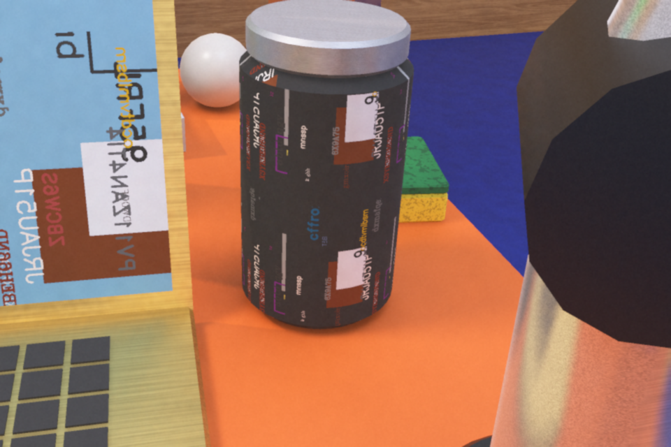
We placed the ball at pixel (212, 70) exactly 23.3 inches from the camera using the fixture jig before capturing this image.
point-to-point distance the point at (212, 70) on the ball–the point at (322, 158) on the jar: 11.3 inches
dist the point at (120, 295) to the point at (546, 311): 9 inches
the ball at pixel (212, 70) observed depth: 23.3 inches
